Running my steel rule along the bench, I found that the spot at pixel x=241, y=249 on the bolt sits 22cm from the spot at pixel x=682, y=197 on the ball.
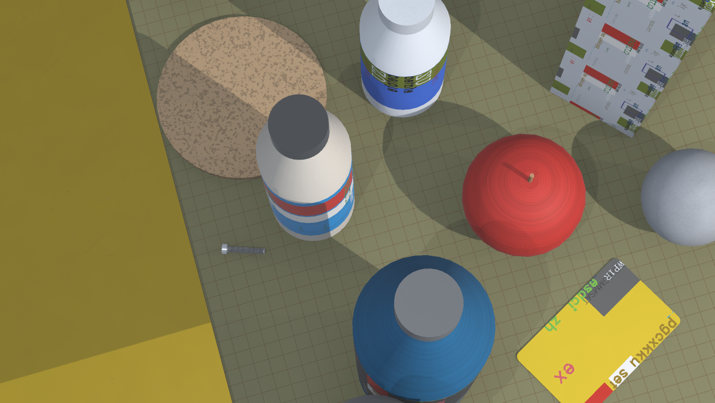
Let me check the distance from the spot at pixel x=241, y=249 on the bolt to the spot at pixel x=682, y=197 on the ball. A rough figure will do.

22cm

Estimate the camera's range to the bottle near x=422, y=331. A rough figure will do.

Approximately 48cm

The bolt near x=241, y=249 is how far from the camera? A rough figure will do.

Approximately 66cm

